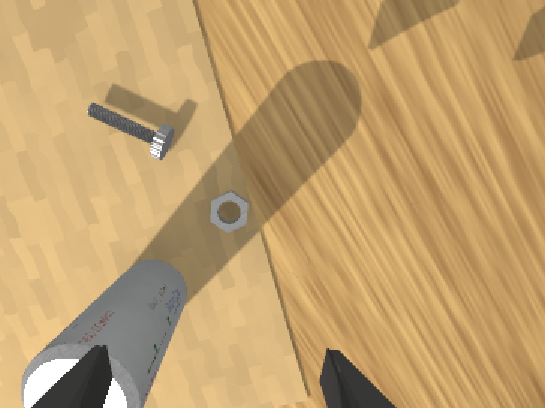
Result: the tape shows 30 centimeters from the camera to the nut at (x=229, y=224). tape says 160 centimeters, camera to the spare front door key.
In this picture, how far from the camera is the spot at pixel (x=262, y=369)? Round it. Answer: 34 centimeters
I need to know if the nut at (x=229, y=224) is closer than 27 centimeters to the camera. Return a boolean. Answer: false
